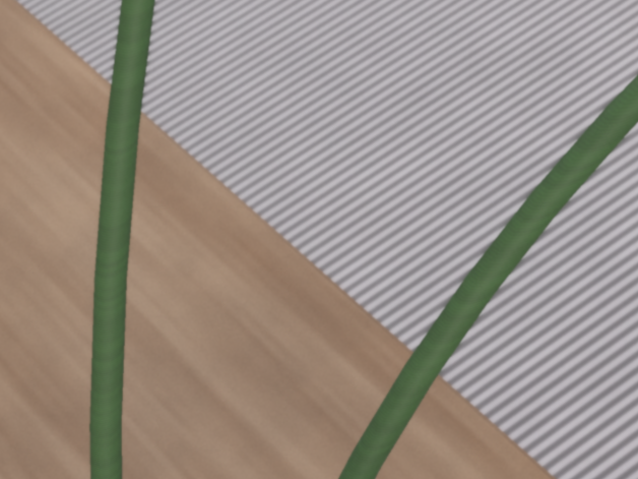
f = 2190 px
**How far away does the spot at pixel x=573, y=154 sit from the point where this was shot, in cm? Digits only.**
25.4

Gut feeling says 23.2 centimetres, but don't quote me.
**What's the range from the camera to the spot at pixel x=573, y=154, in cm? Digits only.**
25.4

